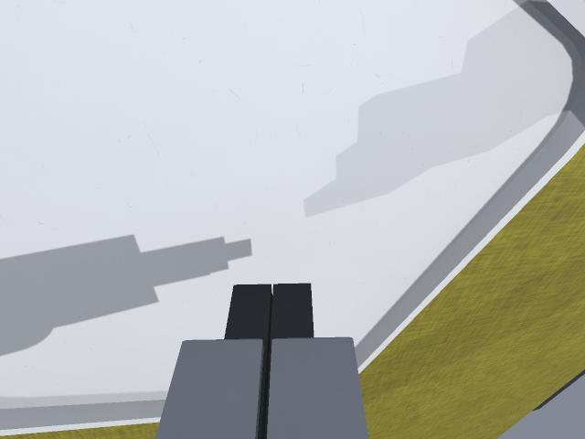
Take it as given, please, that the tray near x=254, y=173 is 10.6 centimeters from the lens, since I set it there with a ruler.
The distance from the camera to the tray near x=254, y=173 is 10.6 centimeters.
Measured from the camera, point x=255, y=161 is 10.3 centimeters away.
